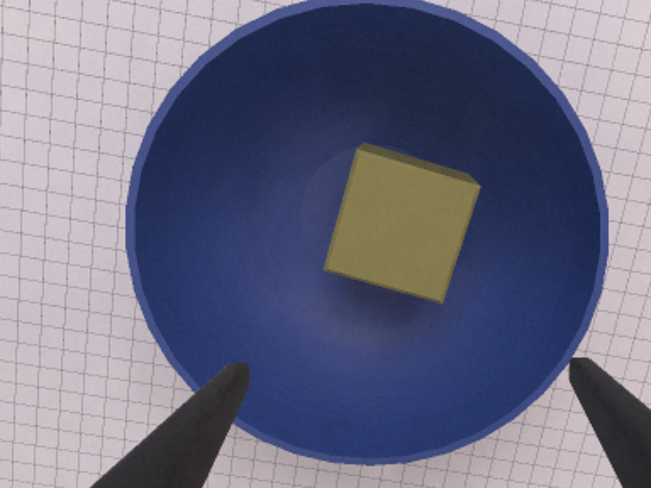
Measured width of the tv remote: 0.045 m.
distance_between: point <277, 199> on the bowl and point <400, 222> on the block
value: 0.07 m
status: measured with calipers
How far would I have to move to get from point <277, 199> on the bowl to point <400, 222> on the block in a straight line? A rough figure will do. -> 0.07 m
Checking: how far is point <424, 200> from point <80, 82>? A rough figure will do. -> 0.16 m
